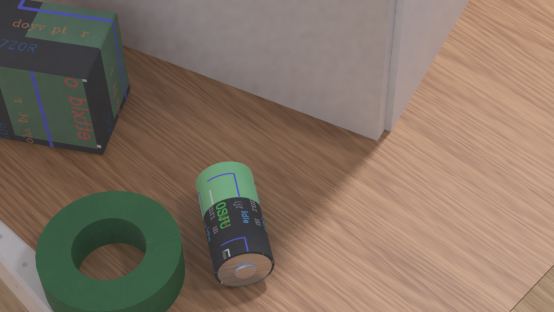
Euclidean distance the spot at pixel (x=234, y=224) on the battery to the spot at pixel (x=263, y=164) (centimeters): 6.1
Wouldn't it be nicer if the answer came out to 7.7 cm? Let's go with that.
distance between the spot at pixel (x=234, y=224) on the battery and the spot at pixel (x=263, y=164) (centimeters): 6.1
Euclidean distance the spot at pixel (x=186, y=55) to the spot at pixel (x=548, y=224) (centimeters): 19.5
